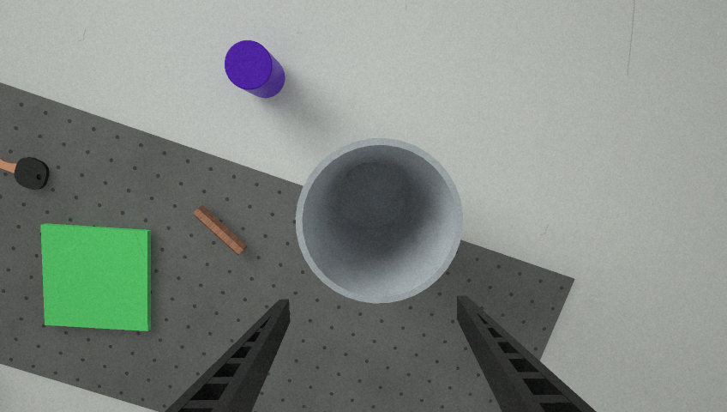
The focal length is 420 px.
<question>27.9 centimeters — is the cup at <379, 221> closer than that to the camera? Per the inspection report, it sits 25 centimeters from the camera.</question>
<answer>Yep</answer>
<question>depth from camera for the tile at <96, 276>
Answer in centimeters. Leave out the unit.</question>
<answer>25.2</answer>
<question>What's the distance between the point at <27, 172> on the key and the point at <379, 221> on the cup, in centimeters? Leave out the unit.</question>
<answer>20.8</answer>
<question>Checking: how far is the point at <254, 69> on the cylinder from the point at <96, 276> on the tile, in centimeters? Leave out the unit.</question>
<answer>16</answer>
